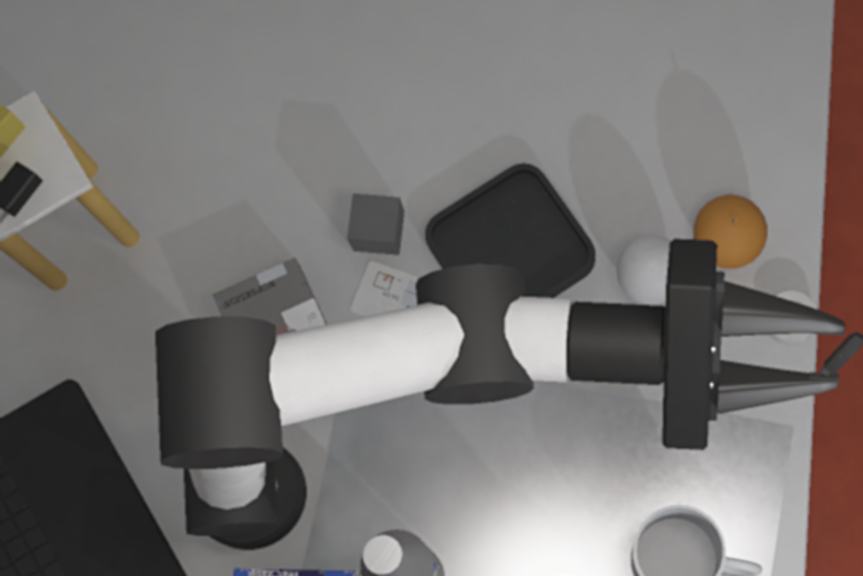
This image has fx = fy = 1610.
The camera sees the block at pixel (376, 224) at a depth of 1.52m.
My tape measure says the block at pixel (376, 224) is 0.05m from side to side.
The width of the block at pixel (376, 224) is 0.05m.
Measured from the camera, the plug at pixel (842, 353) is 1.19m away.
